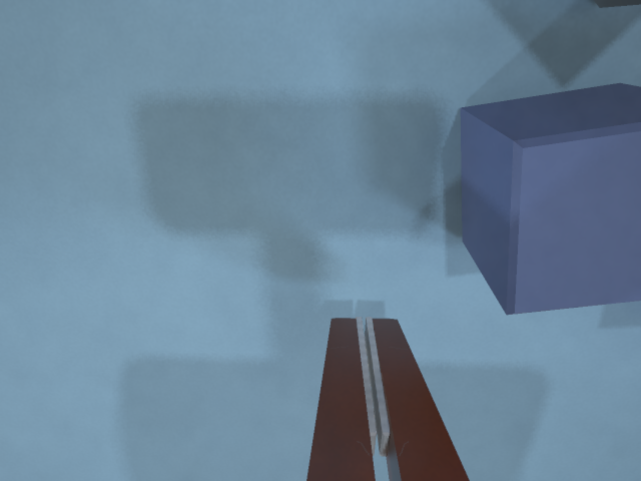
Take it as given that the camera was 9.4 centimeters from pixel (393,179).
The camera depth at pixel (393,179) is 9.4 centimeters.
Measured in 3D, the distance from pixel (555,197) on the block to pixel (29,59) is 10.1 centimeters.
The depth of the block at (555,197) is 6.3 centimeters.
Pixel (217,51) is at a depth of 8.4 centimeters.
